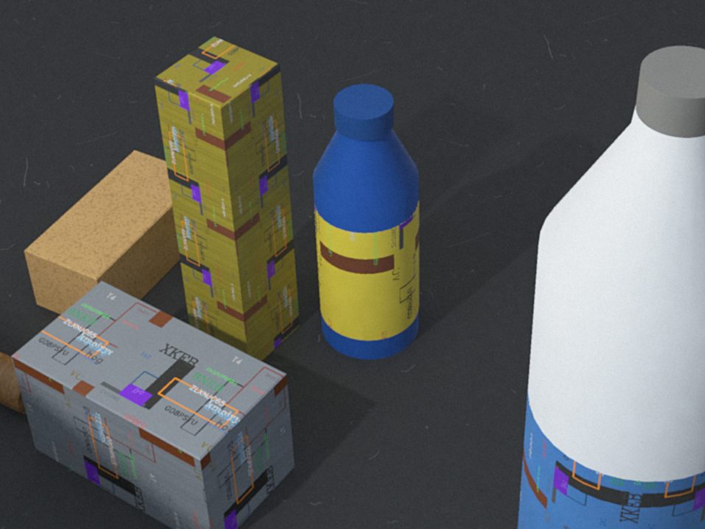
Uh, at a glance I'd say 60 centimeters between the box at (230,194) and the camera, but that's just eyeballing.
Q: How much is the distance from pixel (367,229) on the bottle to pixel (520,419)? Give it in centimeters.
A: Around 13.2 centimeters, point to point.
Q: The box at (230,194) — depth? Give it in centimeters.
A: That's 73.2 centimeters.
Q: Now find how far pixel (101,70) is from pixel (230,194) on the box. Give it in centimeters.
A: Close to 34.2 centimeters.
